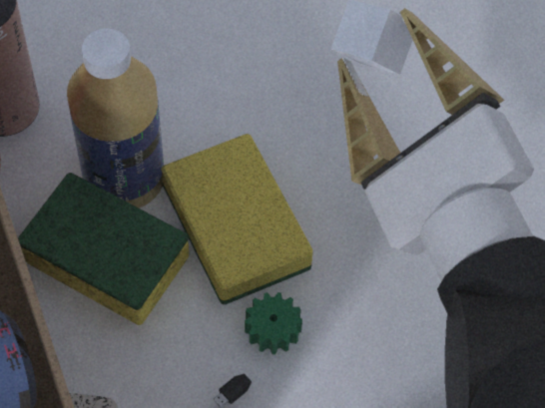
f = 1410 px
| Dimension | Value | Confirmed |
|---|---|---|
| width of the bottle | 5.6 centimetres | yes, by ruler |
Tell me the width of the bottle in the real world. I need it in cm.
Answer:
5.6 centimetres
